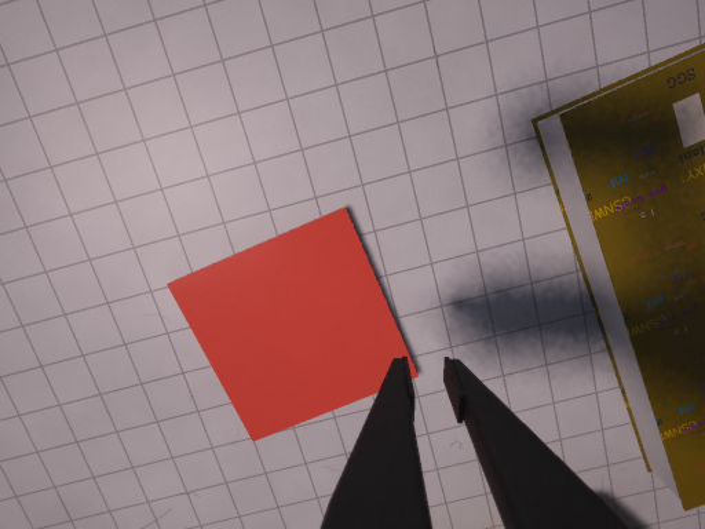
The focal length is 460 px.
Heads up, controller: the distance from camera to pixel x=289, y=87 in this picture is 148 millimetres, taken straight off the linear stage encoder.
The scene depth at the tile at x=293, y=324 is 163 millimetres.
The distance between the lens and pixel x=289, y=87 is 148 millimetres.
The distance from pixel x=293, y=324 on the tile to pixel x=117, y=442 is 86 millimetres.
